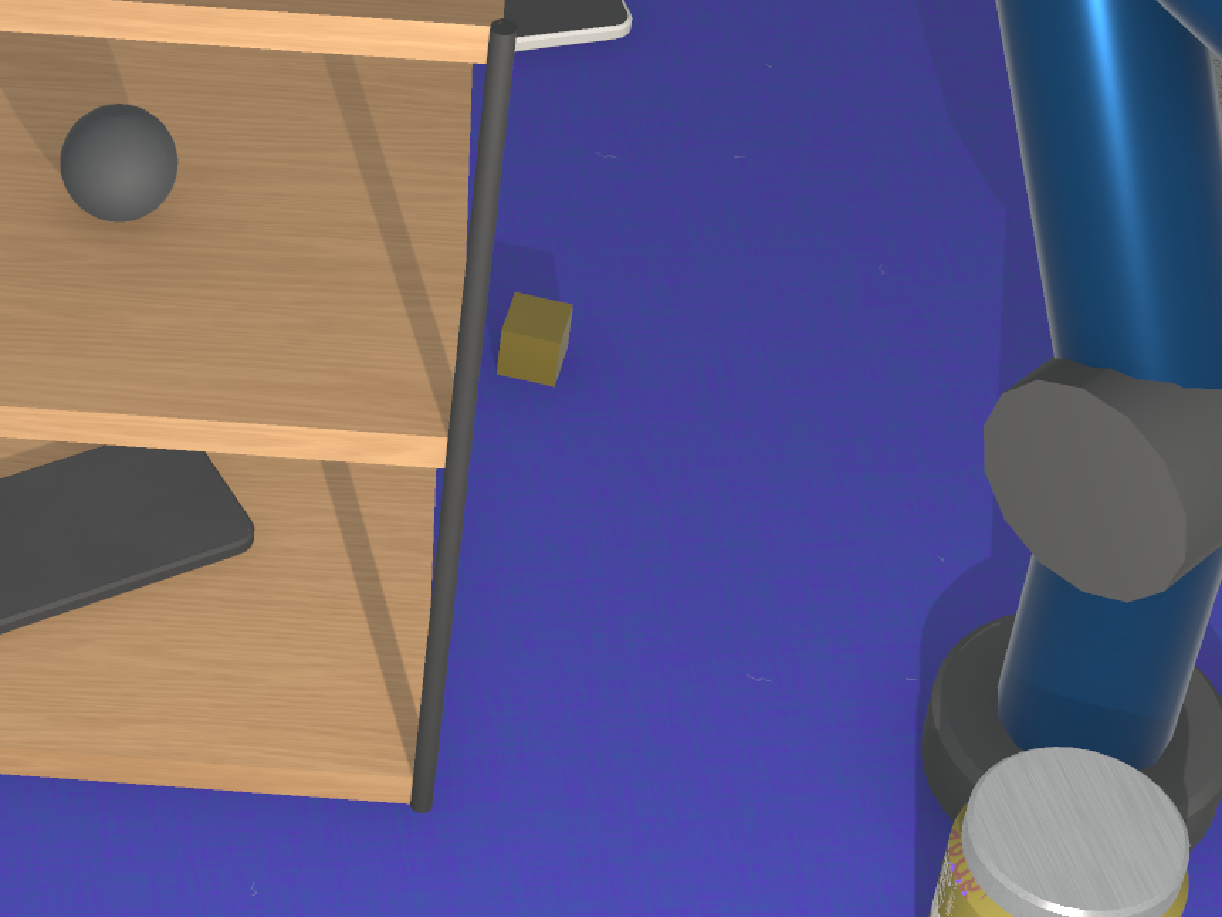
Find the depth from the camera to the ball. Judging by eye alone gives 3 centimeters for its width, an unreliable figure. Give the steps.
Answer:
True size ~ 4.2 cm
Opposite edges: (77, 121), (159, 203)
Size in pixels = sqrt((159 - 77)**2 + (203 - 121)**2) = 116 px
Focal length ~ 3810 px
Distance = focal length * true size / size in pixels = 3810 * 4.2 / 116 = 137.9 cm
